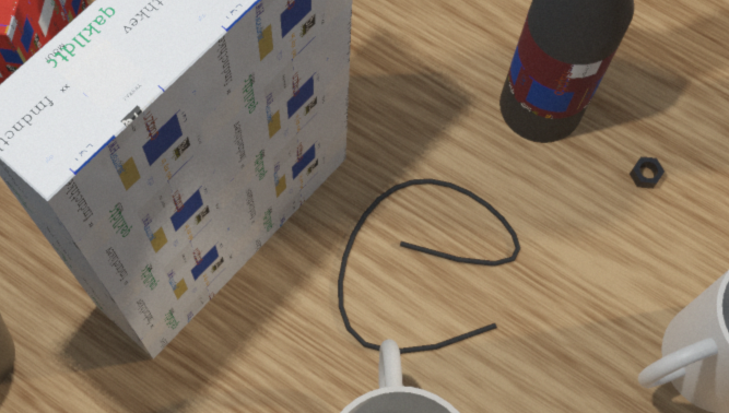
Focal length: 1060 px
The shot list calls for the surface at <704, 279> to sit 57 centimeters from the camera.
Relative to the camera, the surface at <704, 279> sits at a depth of 72.5 centimeters.
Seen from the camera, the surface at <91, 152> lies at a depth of 43.4 centimeters.
